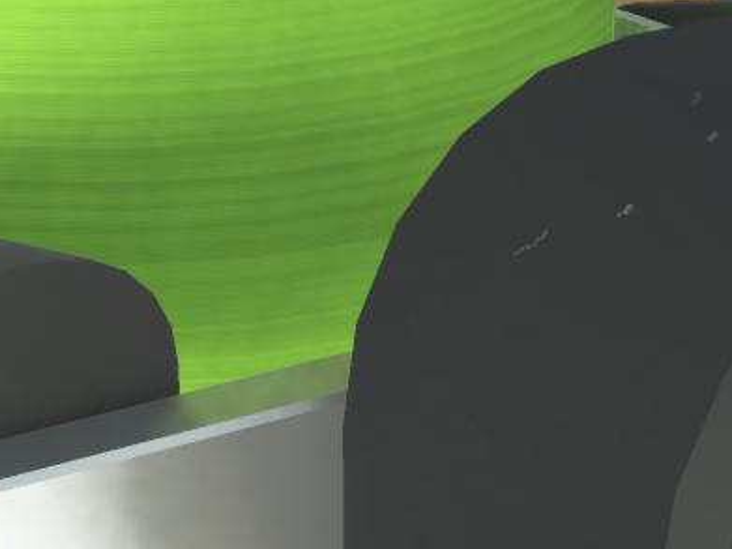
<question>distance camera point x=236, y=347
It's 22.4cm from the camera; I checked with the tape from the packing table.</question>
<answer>22.4cm</answer>
